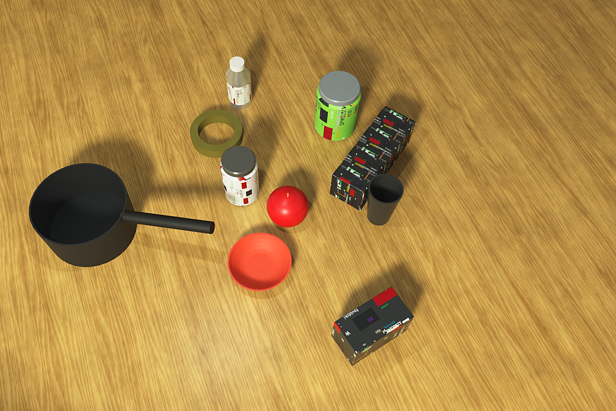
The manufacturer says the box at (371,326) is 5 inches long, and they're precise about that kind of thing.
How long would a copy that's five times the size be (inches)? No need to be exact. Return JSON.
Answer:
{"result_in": 25}
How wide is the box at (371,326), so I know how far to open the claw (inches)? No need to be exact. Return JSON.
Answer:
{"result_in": 3}
